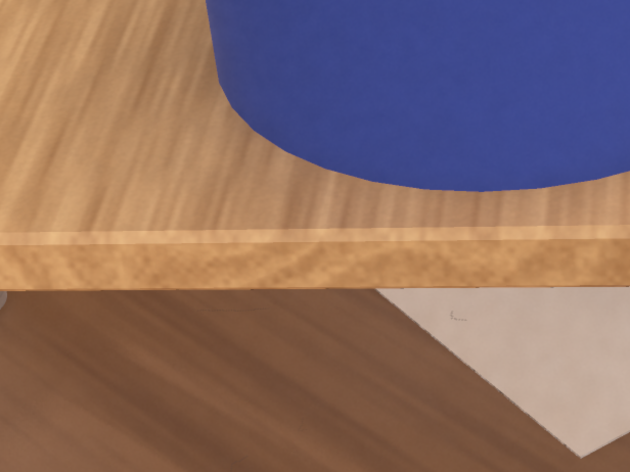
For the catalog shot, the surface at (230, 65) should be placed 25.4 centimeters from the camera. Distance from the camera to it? about 24.5 centimeters
